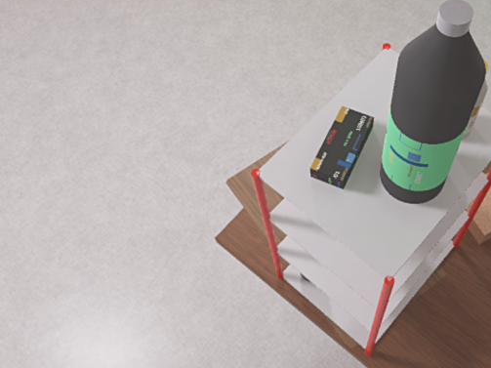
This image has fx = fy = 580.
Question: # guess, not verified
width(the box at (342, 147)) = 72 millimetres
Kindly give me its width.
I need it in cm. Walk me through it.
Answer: Depth ≈ 77.8 cm
Opposite edges: (325, 138), (359, 155)
Size in pixels = sqrt((359 - 325)^2 + (155 - 138)^2) = 38 px
Real size = depth * size in pixels / focal length = 77.8 * 38 / 580 = 5.1 cm
